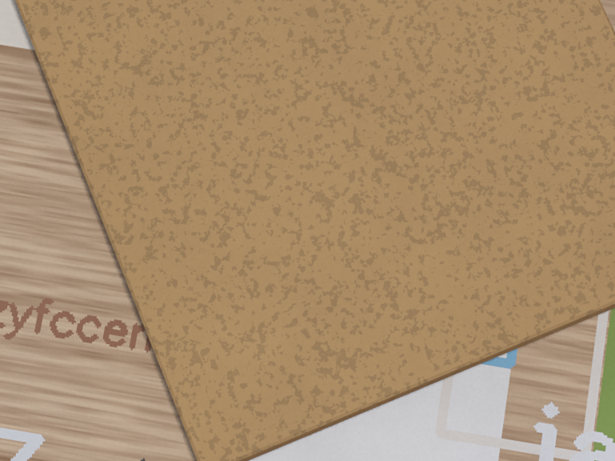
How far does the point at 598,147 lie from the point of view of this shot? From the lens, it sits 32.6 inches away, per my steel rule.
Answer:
32.6 inches
